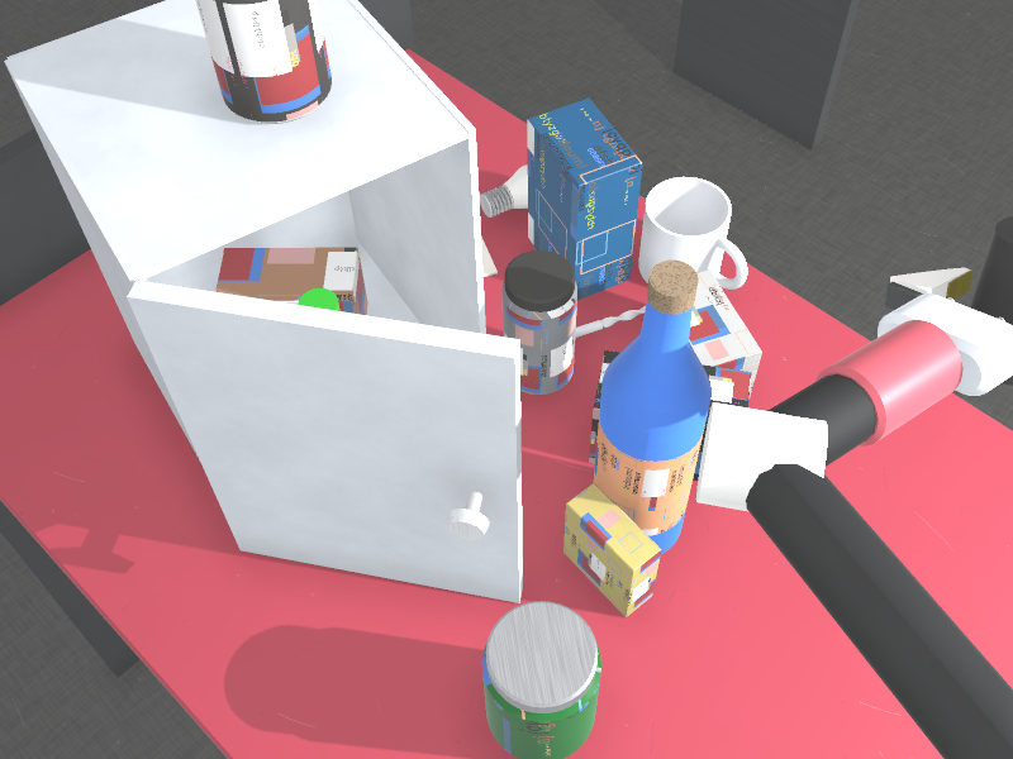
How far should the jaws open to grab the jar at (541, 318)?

2.4 inches.

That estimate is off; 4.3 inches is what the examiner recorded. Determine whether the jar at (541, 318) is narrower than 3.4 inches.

No.

